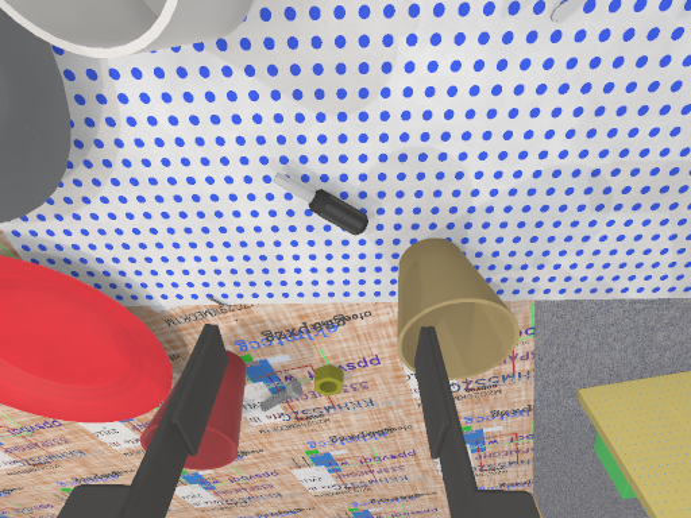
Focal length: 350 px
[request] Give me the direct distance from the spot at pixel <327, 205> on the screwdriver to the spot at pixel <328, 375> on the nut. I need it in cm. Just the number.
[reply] 20.8
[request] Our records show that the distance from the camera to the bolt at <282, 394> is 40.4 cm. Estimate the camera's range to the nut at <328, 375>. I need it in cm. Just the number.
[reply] 37.8
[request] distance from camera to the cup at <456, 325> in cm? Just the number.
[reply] 28.7
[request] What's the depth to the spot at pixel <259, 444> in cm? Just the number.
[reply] 49.5
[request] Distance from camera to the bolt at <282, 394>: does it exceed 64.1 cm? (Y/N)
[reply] N
